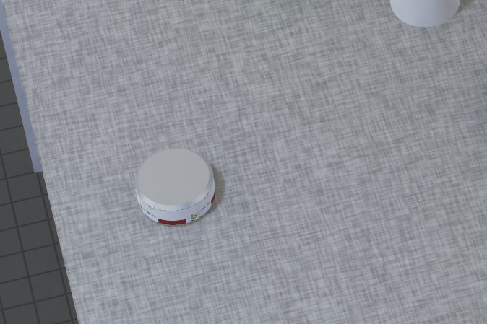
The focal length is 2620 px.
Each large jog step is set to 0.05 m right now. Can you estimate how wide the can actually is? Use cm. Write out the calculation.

Depth: about 282.2 cm
Edge pixels: (136, 193), (213, 180)
Size in pixels = sqrt((213 - 136)^2 + (193 - 180)^2) = 78 px
Physical size = depth * size in pixels / focal length = 282.2 * 78 / 2620 = 8.4 cm
